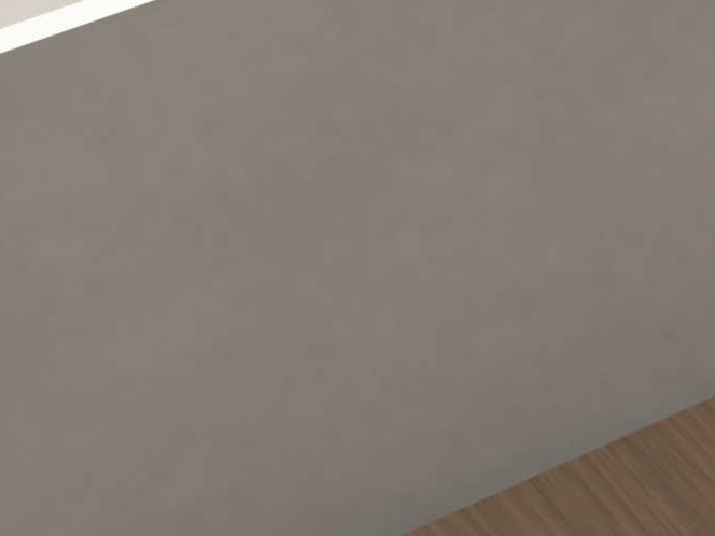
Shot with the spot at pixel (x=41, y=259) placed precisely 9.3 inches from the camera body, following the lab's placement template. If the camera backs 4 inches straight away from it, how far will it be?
13.3 inches
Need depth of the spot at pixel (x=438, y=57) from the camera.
9.5 inches
